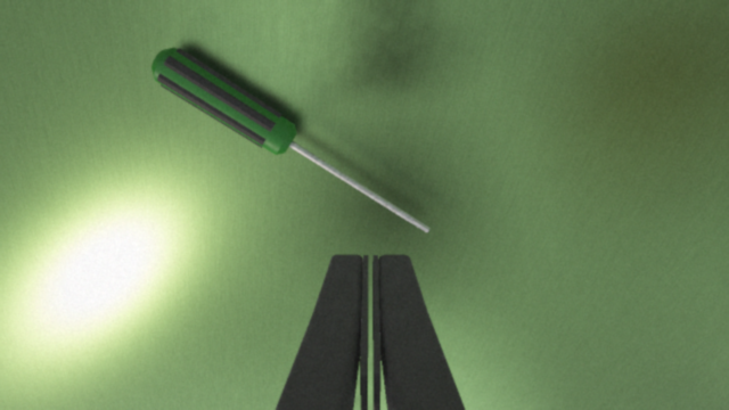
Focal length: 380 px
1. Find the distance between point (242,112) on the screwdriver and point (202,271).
Straight-line distance, point (242,112) on the screwdriver to point (202,271): 114 mm.
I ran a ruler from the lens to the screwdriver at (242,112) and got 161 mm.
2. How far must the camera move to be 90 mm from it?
That comes to 71 mm.
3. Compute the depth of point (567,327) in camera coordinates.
The distance from the camera to point (567,327) is 235 mm.
